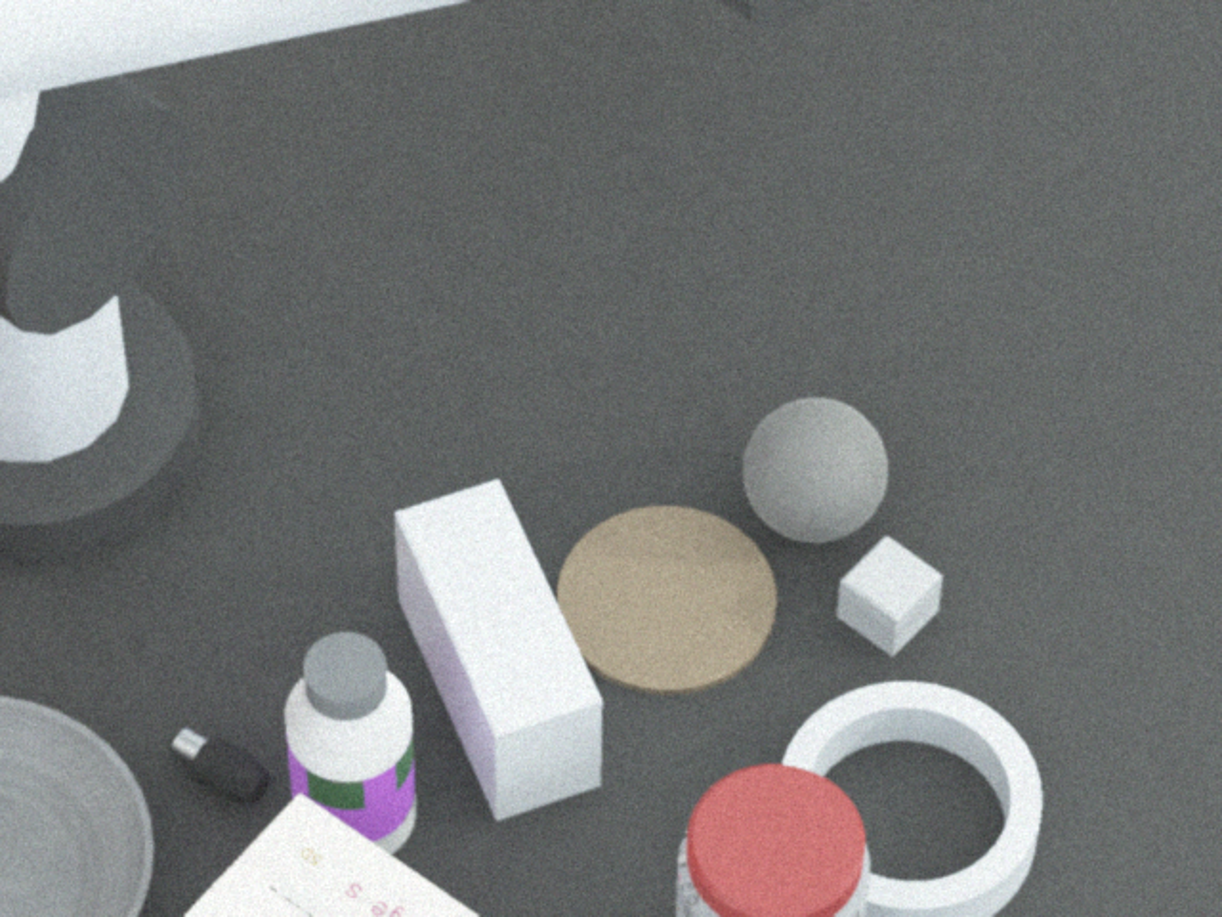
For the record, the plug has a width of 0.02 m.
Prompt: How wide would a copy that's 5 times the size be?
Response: That comes to 0.1 m.

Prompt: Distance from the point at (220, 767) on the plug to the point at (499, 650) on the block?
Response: I get 0.13 m.

